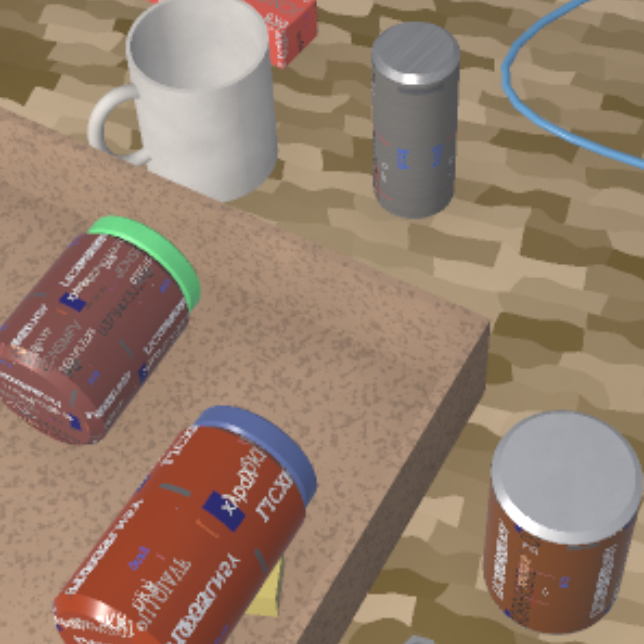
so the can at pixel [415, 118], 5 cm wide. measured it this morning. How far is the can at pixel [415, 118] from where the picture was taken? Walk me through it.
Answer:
True size ≈ 5.0 cm (as stated)
Edge pixels: (374, 120), (456, 120)
Apparent size = 456 - 374 = 82 px
Focal length ≈ 1560 px
Depth = focal length * true size / apparent size = 1560 * 5.0 / 82 = 95.1 cm
